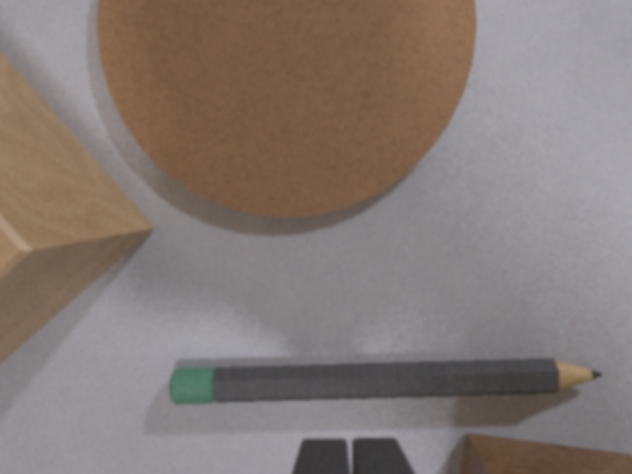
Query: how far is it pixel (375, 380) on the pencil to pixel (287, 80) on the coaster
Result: about 0.083m
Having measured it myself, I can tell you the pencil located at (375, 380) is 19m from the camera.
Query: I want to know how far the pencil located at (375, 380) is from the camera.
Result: I think there's been a mix-up: it looks like 0.16m, not 19m.
